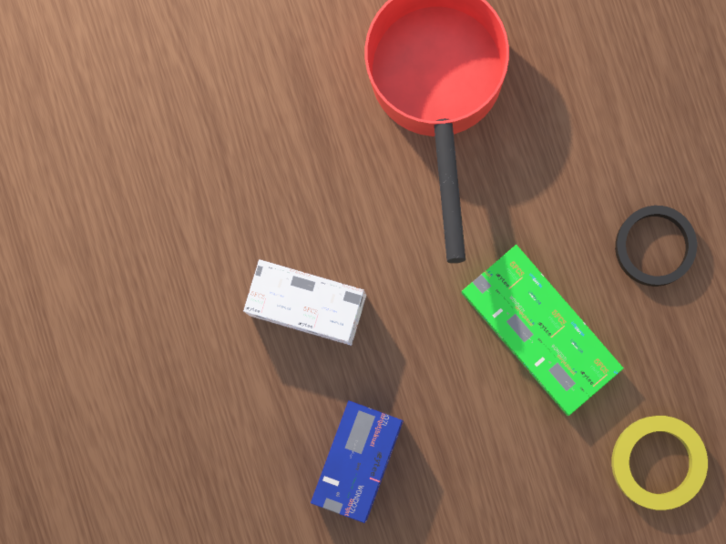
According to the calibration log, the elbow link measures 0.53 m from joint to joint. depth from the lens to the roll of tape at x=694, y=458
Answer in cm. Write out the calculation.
Physical size ~ 11.3 cm
Edge pixels: (612, 463), (707, 463)
Apparent size = 707 - 612 = 95 px
Focal length ~ 1620 px
Distance from the camera = focal length * physical size / apparent size = 1620 * 11.3 / 95 = 192.7 cm
